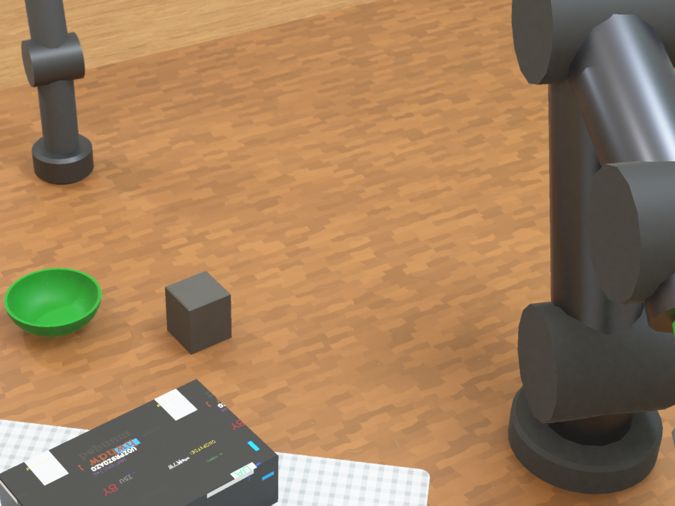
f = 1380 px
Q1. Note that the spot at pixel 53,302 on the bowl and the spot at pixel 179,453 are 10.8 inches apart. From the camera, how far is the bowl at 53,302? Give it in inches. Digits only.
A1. 48.5

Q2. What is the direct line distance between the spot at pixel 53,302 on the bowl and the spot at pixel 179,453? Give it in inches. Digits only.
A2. 10.8

